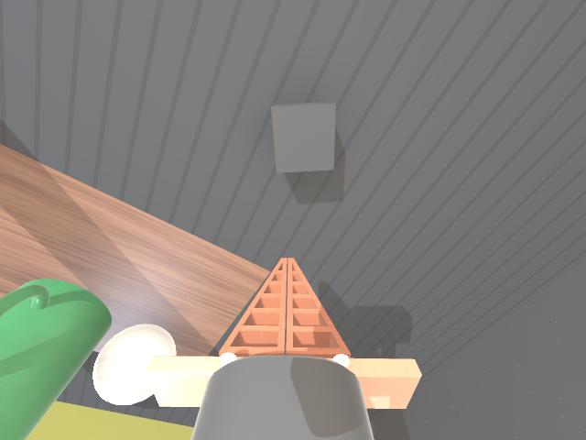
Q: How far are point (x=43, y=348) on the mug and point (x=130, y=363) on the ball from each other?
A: 6.2 cm
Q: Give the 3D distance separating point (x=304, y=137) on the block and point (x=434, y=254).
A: 17 cm
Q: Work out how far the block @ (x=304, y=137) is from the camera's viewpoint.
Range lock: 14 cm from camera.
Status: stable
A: 14 cm
